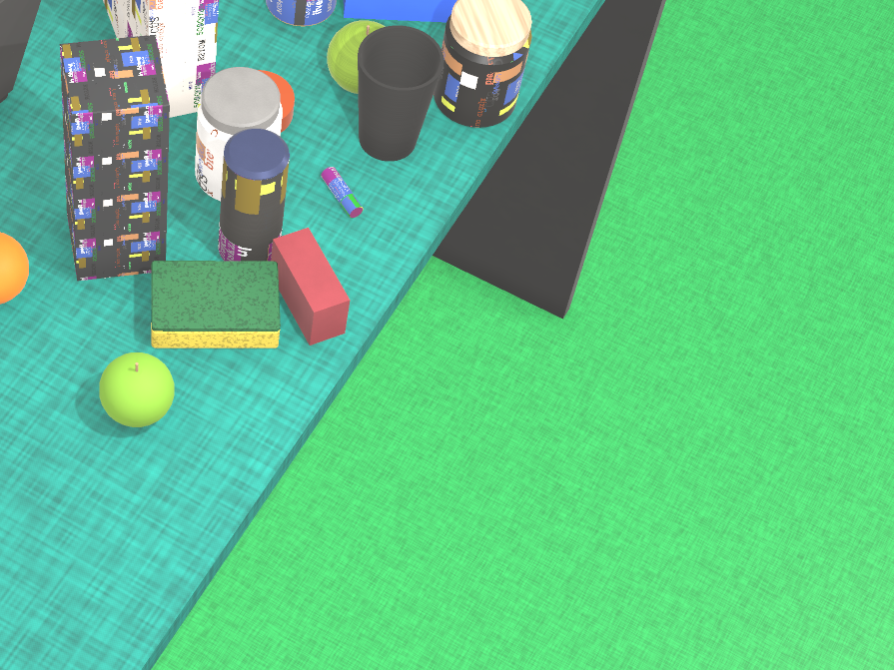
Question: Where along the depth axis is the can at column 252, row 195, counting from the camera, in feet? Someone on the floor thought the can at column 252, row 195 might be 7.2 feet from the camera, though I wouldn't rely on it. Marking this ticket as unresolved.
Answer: Roughly 5.5 feet.

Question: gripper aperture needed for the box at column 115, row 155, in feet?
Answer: Maybe 0.3 feet.

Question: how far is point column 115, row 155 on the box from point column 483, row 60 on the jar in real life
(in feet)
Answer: Somewhere around 1.2 feet.

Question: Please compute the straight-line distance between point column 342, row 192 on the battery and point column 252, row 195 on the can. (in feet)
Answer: roughly 0.5 feet

